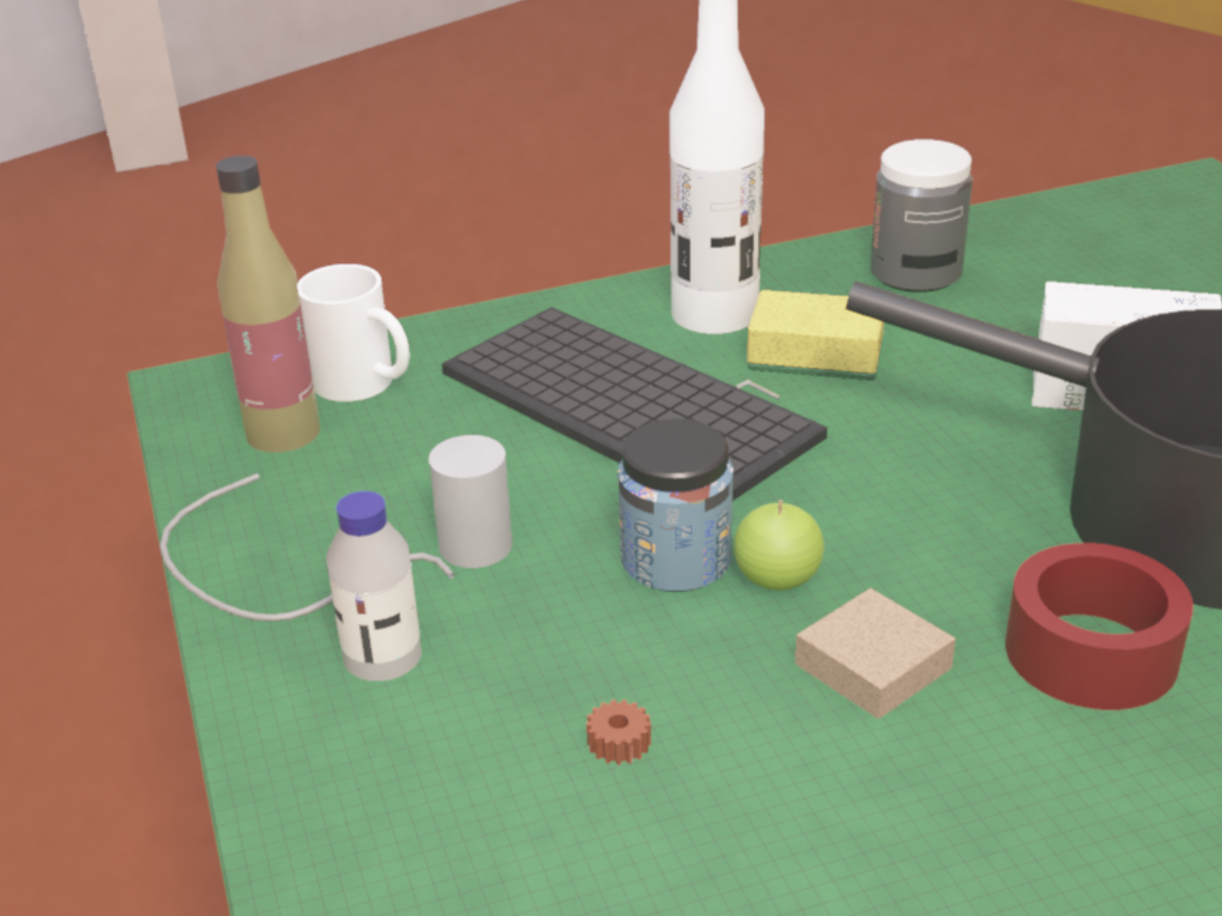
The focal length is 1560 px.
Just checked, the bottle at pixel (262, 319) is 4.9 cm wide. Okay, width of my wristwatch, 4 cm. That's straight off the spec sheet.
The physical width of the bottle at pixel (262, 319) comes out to 4.9 cm.
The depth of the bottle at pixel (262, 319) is 97.2 cm.
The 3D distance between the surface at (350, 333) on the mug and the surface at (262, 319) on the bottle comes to 8.9 cm.
